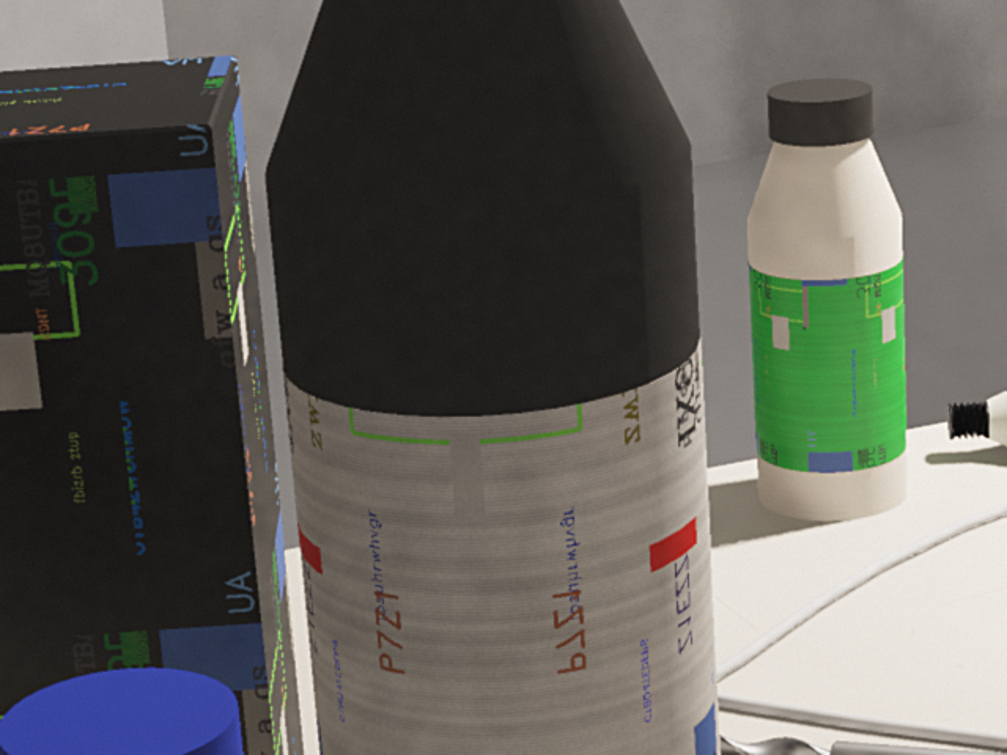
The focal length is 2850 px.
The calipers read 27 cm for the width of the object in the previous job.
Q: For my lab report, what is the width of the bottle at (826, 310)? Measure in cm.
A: 4 cm
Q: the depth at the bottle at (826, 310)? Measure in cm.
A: 81 cm
